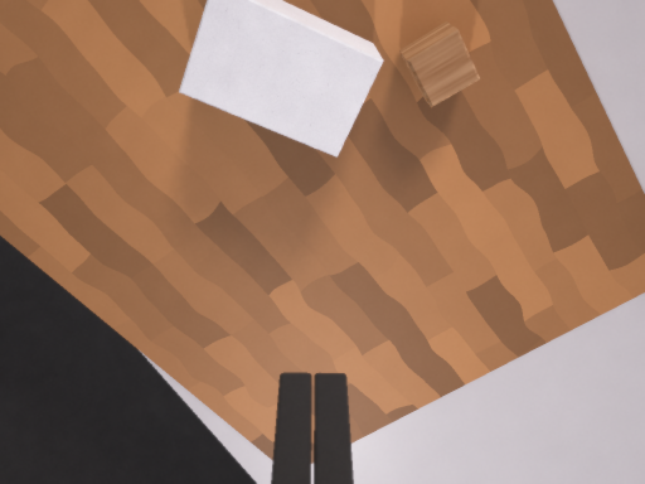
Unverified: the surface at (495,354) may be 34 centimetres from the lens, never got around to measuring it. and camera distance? 37.4 centimetres.
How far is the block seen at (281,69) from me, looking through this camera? 23.3 centimetres.
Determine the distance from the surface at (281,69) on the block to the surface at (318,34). 2.1 centimetres.
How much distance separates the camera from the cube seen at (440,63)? 25 centimetres.
